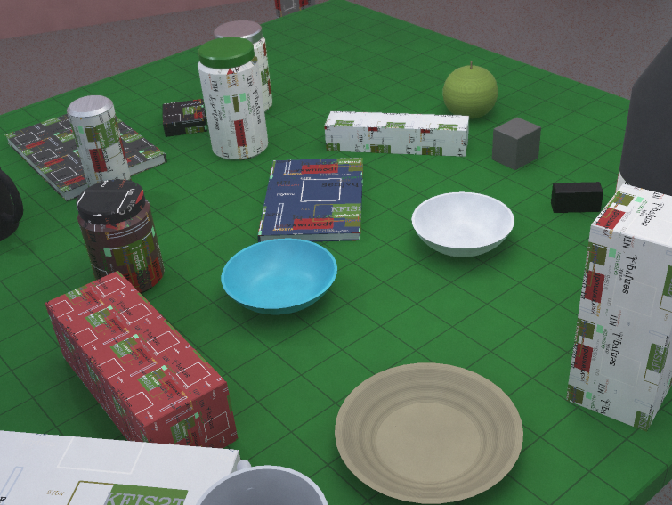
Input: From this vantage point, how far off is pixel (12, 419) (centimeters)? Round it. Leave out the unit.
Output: 77
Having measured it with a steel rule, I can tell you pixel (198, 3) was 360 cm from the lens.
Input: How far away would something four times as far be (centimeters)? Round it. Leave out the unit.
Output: 1440
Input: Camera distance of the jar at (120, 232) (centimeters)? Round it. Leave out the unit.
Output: 87
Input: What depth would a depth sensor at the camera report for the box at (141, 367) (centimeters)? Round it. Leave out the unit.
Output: 72
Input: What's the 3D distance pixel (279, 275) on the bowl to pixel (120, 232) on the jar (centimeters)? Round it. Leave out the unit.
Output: 18
